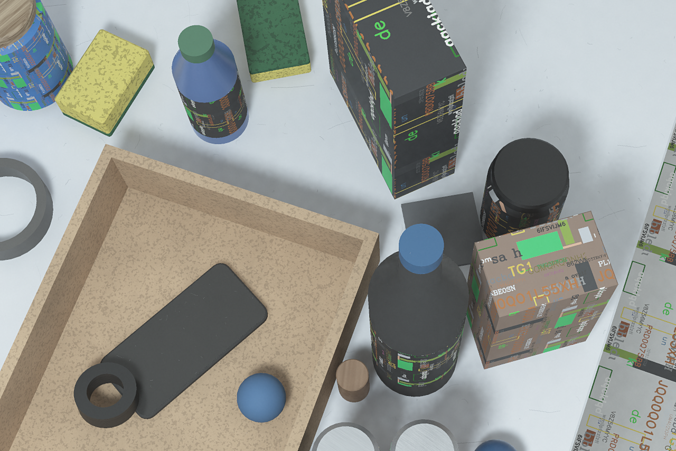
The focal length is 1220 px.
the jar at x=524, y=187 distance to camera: 1.02 meters
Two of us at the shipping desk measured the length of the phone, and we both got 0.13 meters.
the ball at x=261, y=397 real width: 0.04 meters
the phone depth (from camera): 1.1 meters
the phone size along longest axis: 0.13 meters
